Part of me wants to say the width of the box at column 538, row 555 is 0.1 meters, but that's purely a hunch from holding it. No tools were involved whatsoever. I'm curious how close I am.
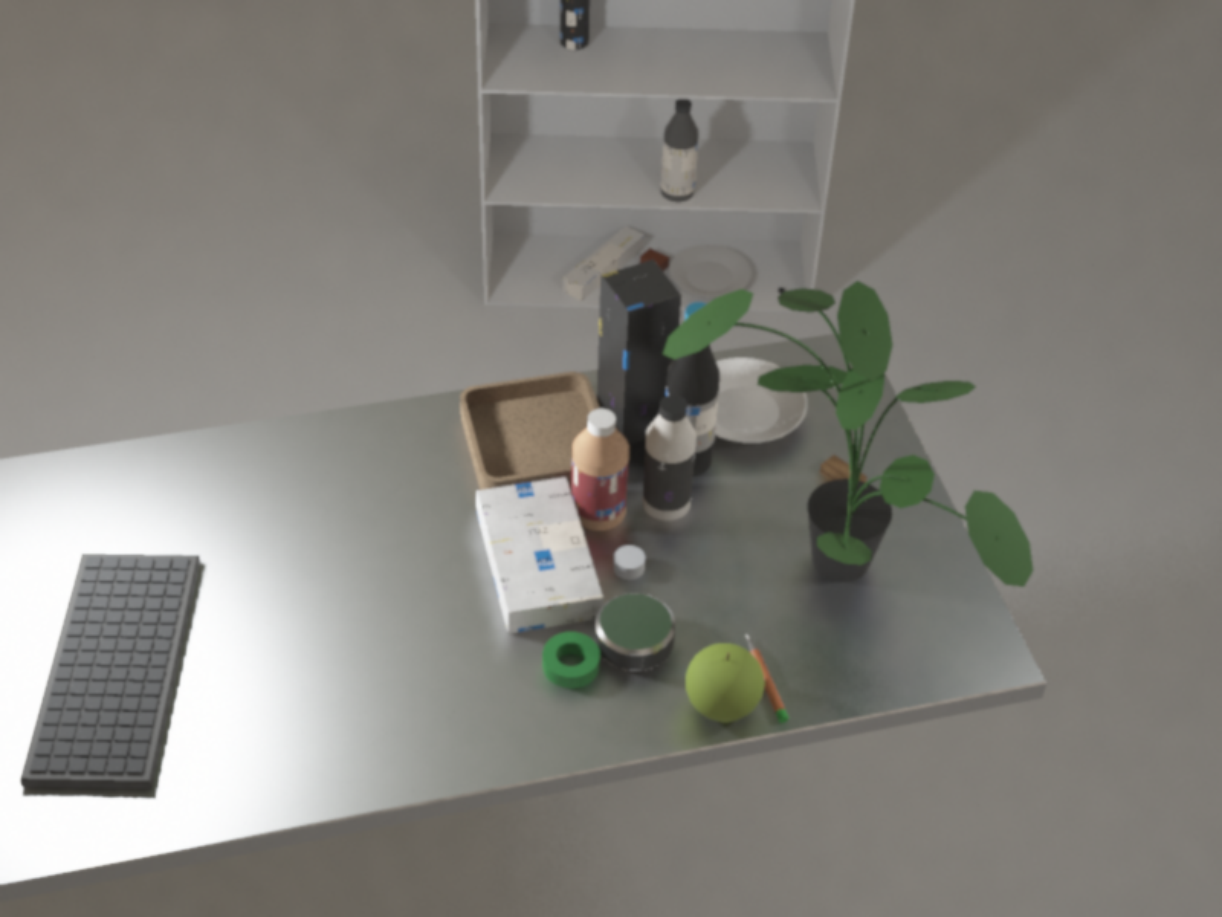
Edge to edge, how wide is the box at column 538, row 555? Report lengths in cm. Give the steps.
Distance from the camera ≈ 199.2 cm
Opposite edges: (491, 566), (585, 542)
Span in pixels = √((585 - 491)² + (566 - 542)²) = 97 px
Focal length ≈ 1820 px
Actual span = distance from the camera × span in pixels / focal length = 199.2 × 97 / 1820 = 10.6 cm
